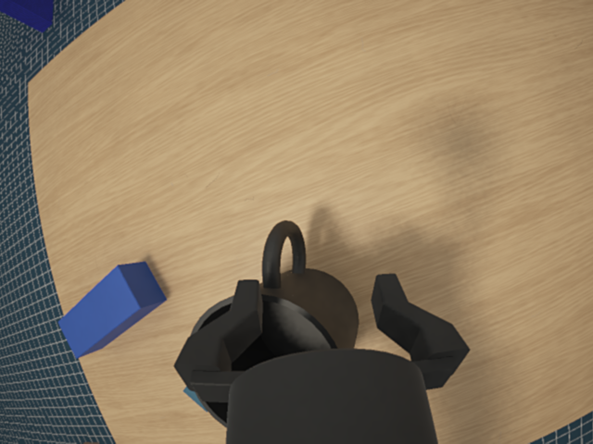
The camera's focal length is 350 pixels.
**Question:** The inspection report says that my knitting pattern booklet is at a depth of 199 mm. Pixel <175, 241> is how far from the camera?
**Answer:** 303 mm

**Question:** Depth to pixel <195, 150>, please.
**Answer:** 300 mm

